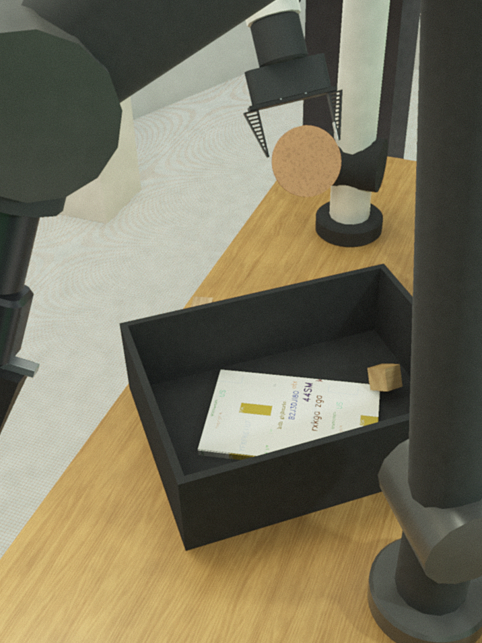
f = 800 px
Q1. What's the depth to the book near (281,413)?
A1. The depth is 109.7 centimeters.

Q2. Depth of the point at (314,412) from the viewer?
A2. Roughly 109.6 centimeters from the viewpoint.

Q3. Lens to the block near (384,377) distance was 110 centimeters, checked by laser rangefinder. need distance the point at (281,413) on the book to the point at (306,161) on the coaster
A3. 34.4 centimeters

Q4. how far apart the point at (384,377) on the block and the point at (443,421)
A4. 44.9 centimeters

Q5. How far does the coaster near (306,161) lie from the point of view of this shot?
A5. The depth is 107.1 centimeters.

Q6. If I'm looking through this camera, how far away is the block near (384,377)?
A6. Using the given value, 110 centimeters.

